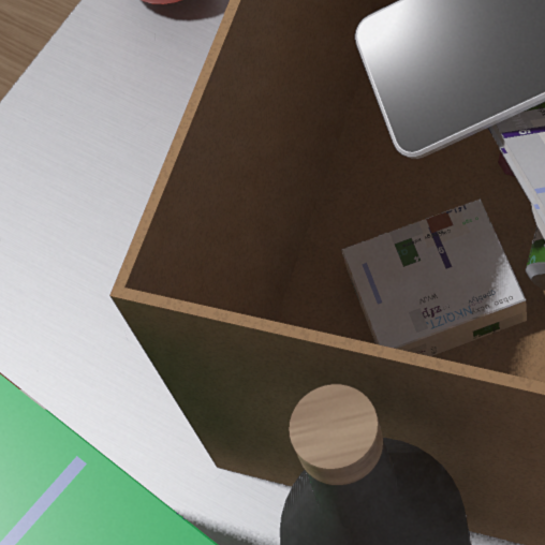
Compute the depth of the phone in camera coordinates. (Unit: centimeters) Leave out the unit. 71.5
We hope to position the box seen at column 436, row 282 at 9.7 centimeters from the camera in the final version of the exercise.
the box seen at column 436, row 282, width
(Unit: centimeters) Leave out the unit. 8.4
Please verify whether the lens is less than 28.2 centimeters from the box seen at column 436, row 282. no
